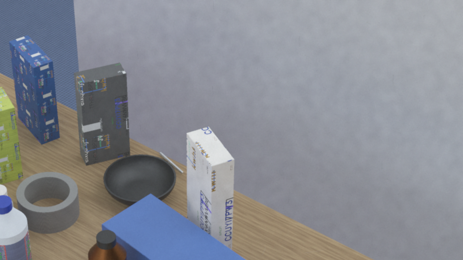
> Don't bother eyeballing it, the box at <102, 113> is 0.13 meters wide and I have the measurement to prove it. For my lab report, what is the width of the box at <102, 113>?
0.13 meters
